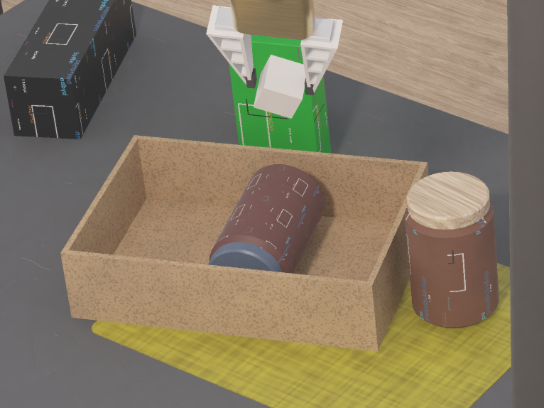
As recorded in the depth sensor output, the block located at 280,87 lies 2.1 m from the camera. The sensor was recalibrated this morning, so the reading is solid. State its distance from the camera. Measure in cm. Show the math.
Depth = 210.0 cm (from the question)
No estimate is needed, so the answer is 210.0 cm.
